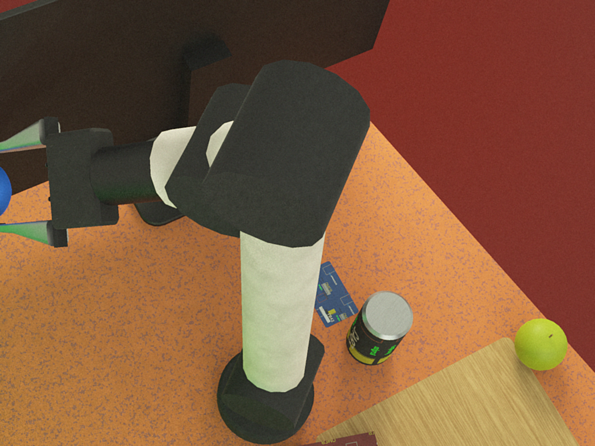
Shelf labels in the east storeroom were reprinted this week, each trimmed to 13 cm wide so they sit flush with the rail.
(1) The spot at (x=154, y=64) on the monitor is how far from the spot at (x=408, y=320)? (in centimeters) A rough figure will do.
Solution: about 45 cm
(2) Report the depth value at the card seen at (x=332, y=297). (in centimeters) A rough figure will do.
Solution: about 137 cm
